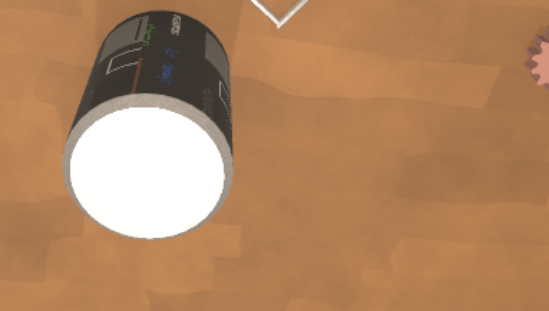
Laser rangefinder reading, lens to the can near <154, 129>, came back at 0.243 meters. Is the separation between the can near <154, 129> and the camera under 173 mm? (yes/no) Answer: no
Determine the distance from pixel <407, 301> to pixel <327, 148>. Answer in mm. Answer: 102
